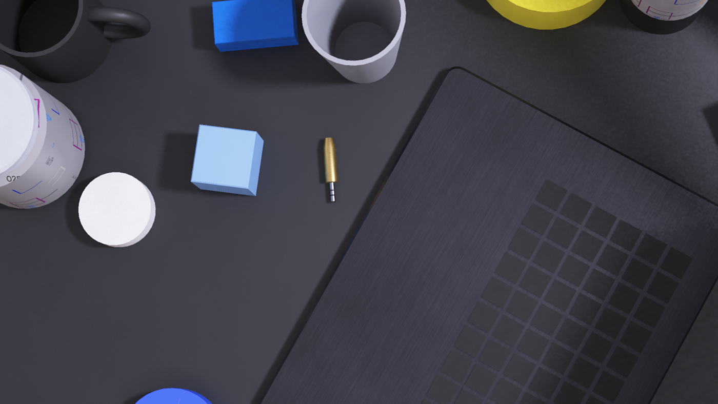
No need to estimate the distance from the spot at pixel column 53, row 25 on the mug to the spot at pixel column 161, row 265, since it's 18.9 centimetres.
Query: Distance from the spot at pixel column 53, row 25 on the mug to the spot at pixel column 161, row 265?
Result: 18.9 centimetres
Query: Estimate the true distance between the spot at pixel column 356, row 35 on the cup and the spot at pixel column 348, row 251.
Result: 15.4 centimetres
